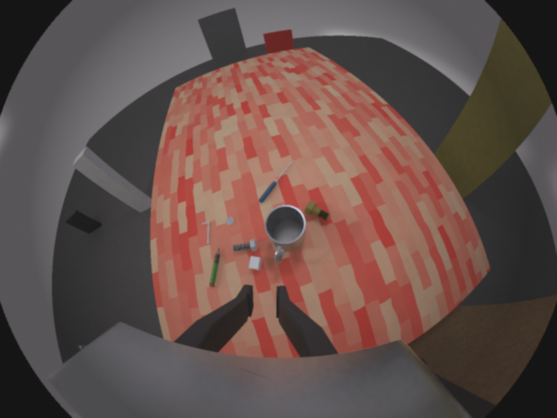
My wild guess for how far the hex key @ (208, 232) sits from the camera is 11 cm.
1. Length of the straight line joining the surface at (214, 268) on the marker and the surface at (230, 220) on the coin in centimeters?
12.7 cm
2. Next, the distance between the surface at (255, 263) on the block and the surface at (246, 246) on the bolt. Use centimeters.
4.5 cm
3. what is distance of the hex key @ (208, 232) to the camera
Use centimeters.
44.4 cm
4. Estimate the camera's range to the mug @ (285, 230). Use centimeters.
42.1 cm
